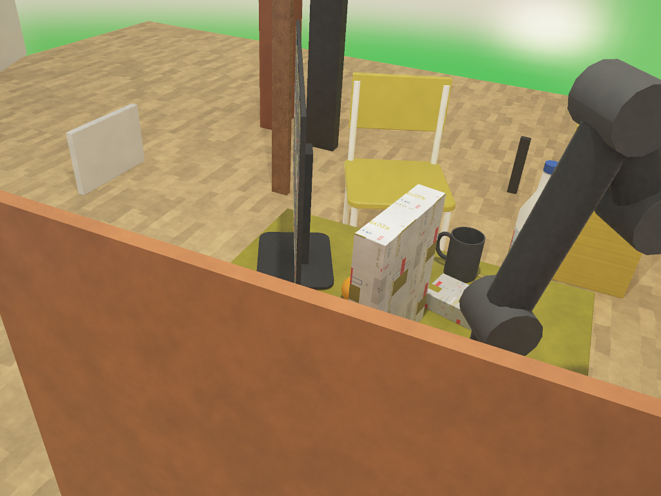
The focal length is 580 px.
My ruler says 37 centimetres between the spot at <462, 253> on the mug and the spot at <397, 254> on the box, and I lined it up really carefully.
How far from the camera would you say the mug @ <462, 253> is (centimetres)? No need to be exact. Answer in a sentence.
The mug @ <462, 253> is at a depth of 125 centimetres.
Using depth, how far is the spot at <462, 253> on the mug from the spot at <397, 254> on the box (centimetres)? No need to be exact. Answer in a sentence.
As the crow flies, the spot at <462, 253> on the mug to the spot at <397, 254> on the box is 37 centimetres.
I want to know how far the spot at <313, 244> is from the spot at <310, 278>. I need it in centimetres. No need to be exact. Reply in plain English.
Straight-line distance, the spot at <313, 244> to the spot at <310, 278>: 13 centimetres.
